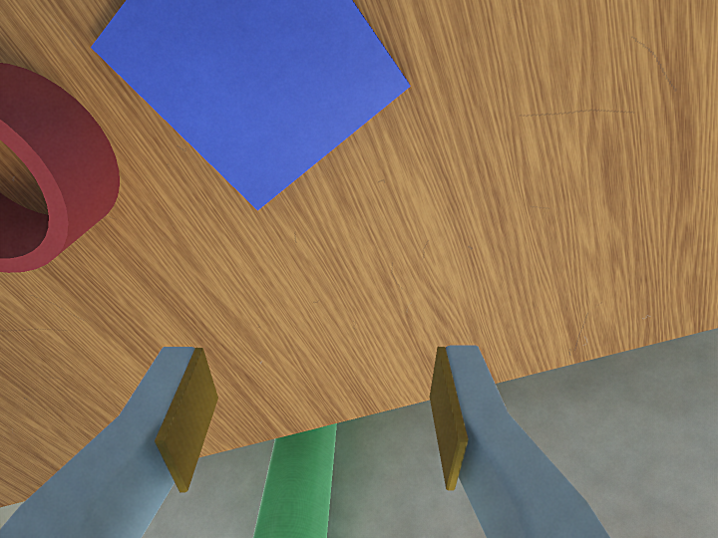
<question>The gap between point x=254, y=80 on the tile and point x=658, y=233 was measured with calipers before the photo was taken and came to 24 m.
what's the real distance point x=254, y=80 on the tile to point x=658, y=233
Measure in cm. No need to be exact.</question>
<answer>24 m can't be right. It looks like about 24 centimeters.</answer>
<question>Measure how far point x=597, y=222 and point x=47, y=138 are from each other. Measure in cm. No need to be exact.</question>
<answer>~29 centimeters</answer>
